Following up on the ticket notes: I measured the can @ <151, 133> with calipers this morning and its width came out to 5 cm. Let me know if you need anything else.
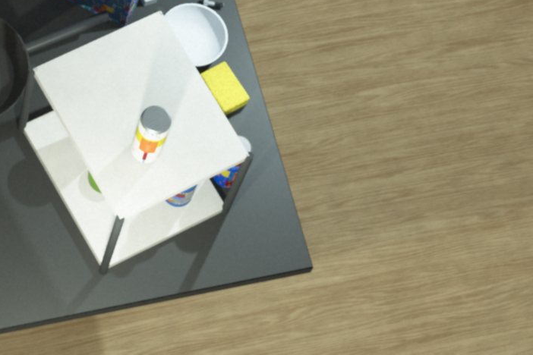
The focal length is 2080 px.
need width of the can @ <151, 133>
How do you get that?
Actual span = 5.0 cm (as stated)
There's nothing to calculate: the width is 5.0 cm.
